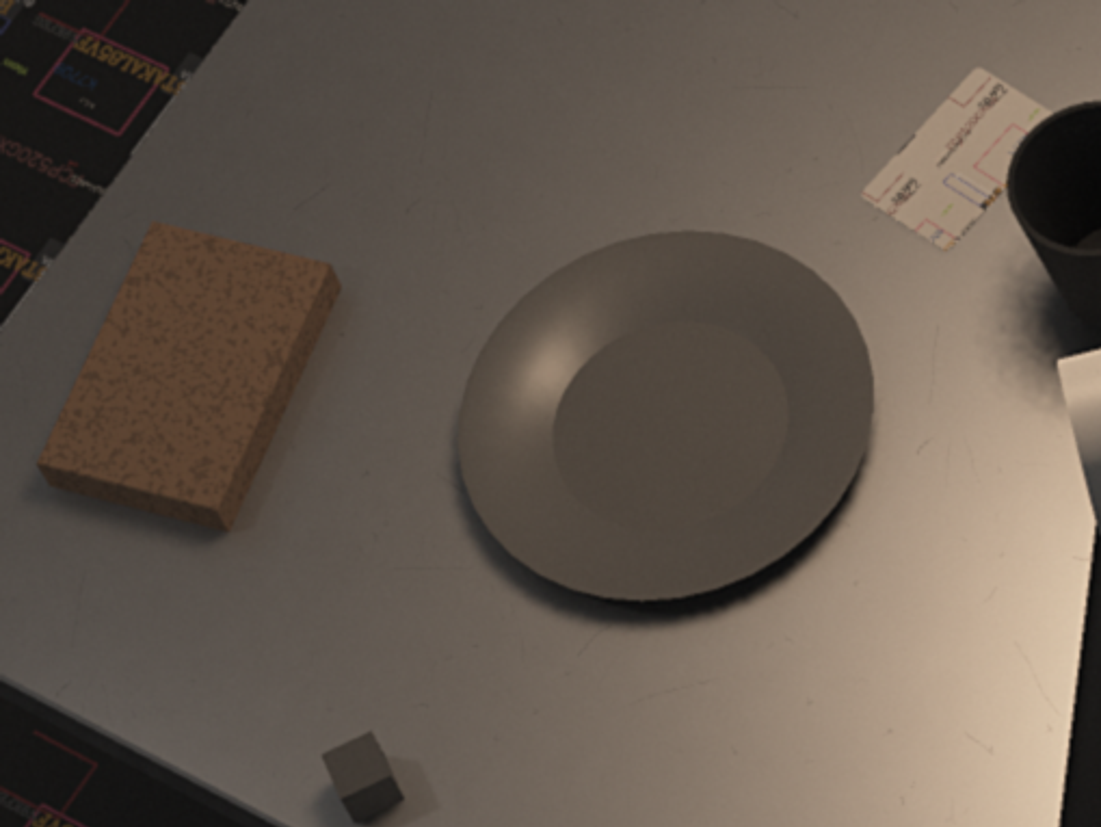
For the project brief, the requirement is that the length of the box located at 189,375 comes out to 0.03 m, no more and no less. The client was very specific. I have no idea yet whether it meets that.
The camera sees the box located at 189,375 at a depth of 2.54 m.
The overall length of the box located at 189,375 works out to 0.14 m.
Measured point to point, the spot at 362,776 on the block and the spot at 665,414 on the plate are 0.22 m apart.
